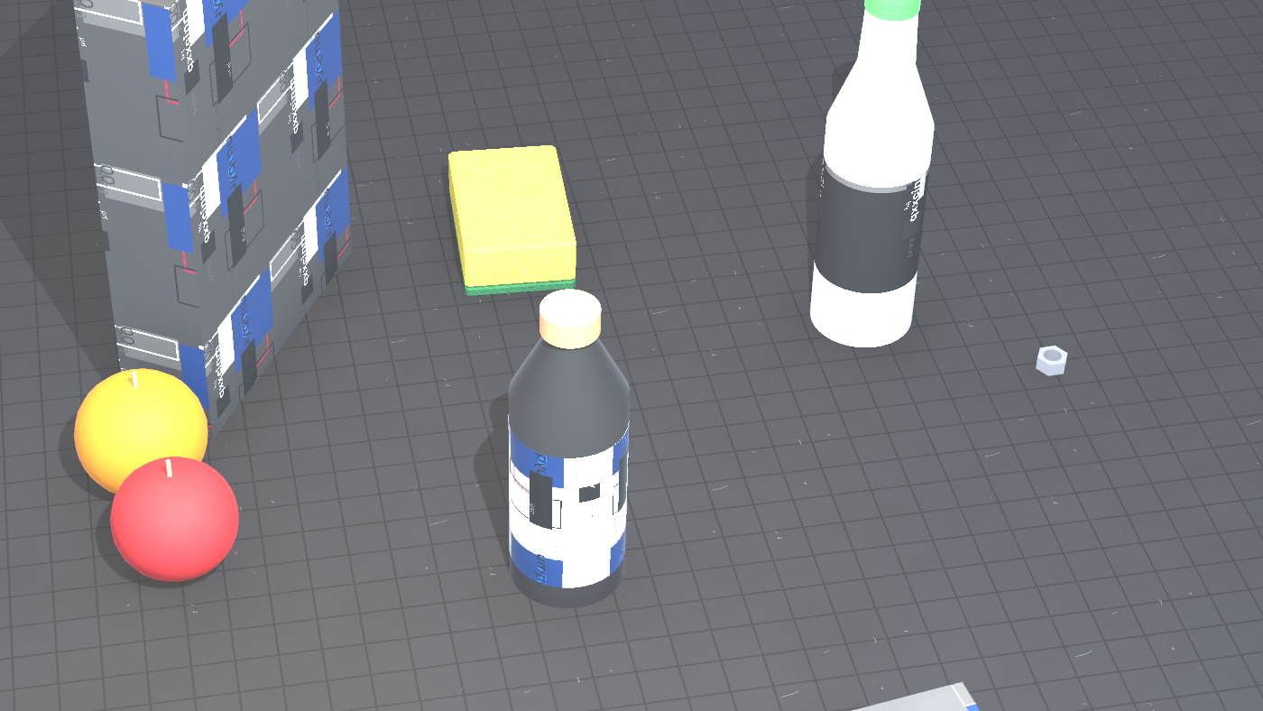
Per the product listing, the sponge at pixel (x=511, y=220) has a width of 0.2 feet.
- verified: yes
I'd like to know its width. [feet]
0.2 feet wide.
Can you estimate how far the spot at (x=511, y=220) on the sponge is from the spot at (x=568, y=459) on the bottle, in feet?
I get 0.9 feet.
